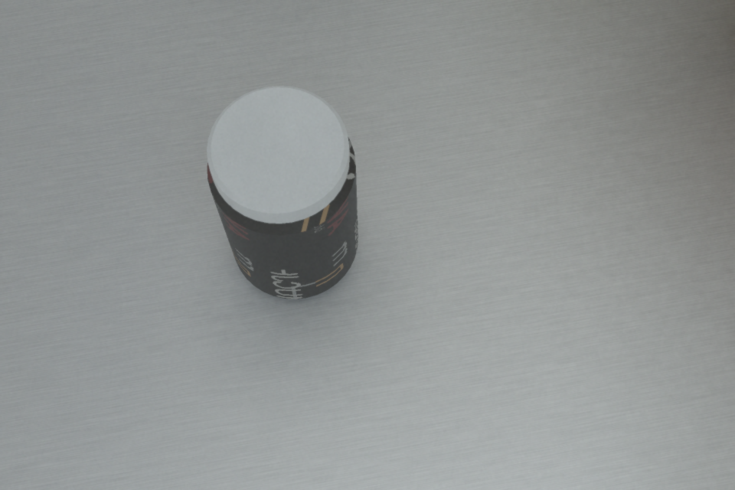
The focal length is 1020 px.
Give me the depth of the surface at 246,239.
45.5cm
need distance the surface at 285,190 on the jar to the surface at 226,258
12.3cm
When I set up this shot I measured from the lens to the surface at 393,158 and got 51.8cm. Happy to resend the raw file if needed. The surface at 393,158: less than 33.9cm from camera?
no
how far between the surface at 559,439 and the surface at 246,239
17.1cm
